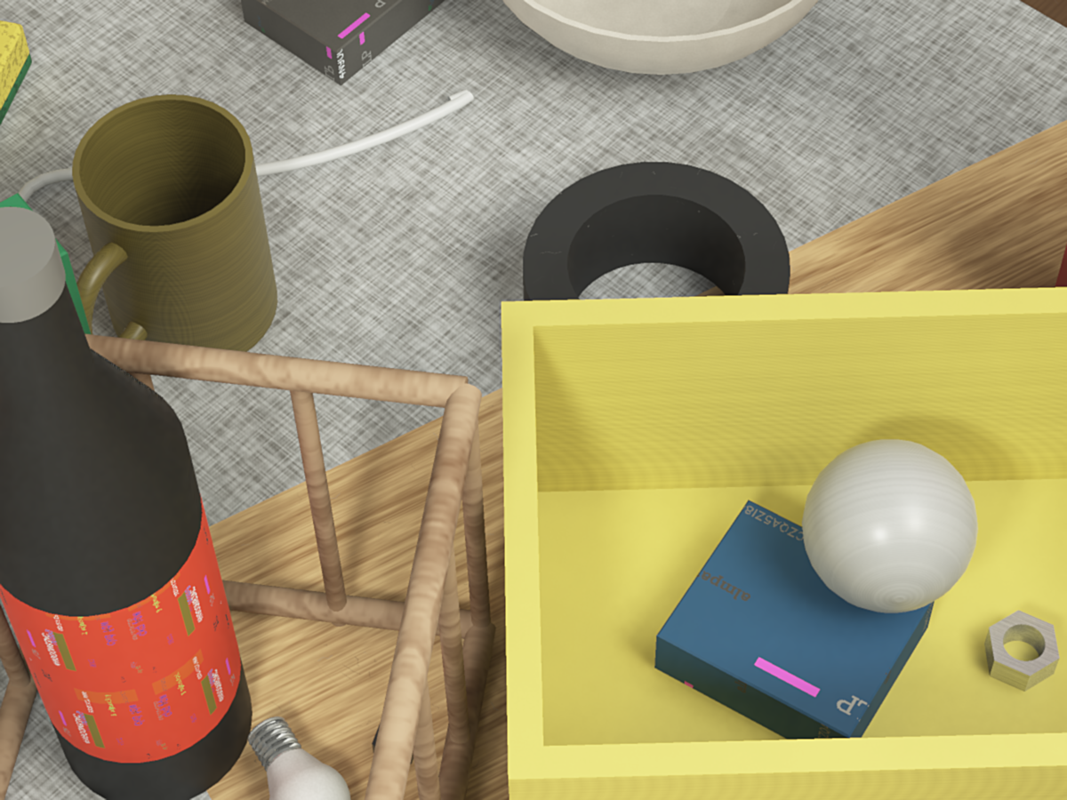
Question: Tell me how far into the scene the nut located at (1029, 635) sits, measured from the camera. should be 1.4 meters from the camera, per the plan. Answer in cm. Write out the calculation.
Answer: Physical size: about 2.9 cm
Edge pixels: (986, 635), (1056, 665)
Size in pixels = sqrt((1056 - 986)^2 + (665 - 635)^2) = 76 px
Focal length: about 2330 px
Depth = focal length * physical size / size in pixels = 2330 * 2.9 / 76 = 88.9 cm
